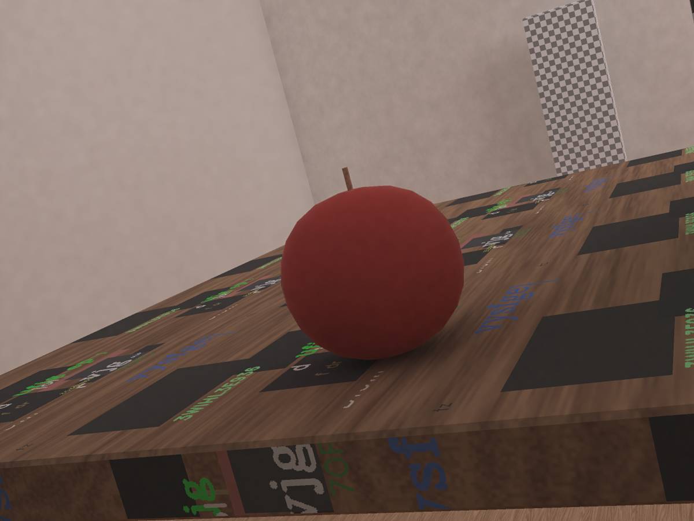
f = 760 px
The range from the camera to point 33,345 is 298.5cm.
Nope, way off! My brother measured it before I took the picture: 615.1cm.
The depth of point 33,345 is 615.1cm.
